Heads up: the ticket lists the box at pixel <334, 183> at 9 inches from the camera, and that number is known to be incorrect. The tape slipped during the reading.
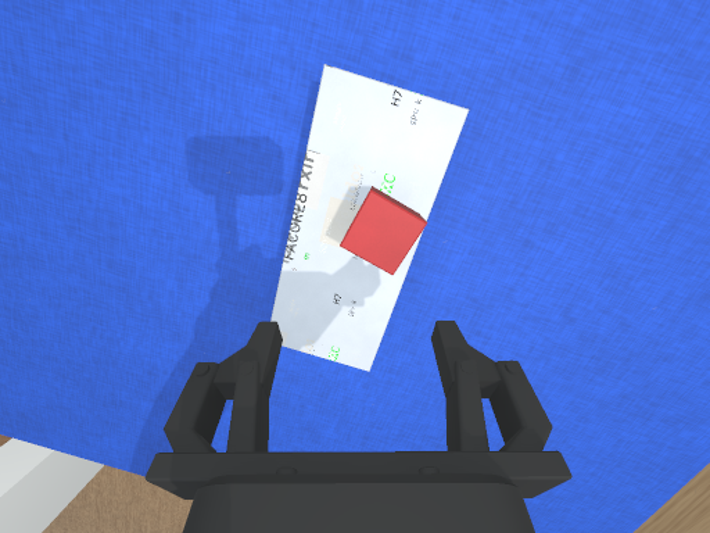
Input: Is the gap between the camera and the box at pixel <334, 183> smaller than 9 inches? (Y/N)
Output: Y
